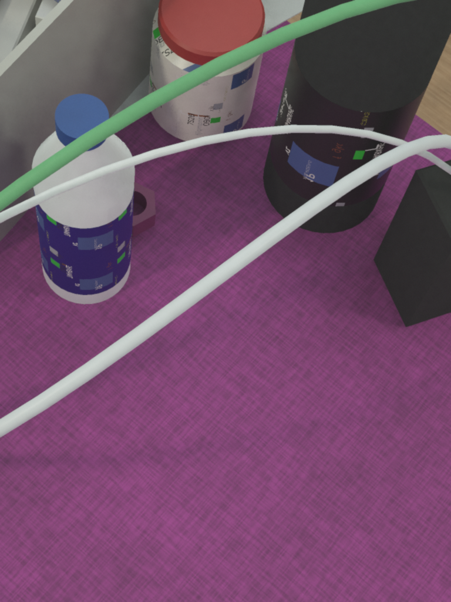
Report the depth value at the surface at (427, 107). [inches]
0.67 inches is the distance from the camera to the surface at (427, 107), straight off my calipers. I think there's been a mix-up: it looks like 66.4 inches, not 0.67 inches.
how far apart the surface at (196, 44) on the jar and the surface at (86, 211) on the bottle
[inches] Somewhere around 6.1 inches.
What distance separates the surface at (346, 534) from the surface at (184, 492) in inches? ~4.3 inches
